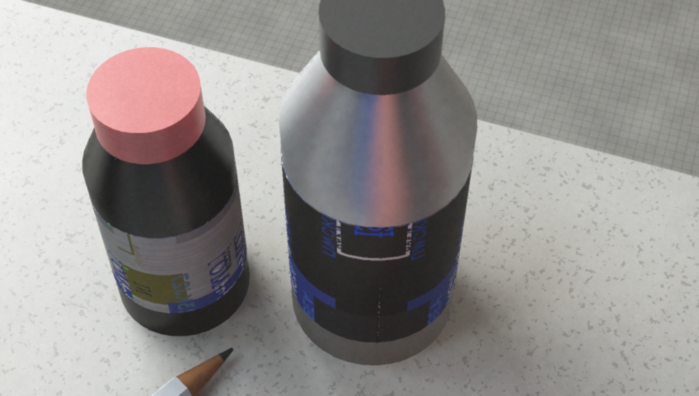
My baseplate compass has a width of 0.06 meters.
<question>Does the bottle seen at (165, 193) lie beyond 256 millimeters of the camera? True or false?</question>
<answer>true</answer>
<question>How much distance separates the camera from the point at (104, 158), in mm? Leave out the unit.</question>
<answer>311</answer>
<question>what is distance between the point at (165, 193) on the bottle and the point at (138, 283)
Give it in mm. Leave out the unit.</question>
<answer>45</answer>
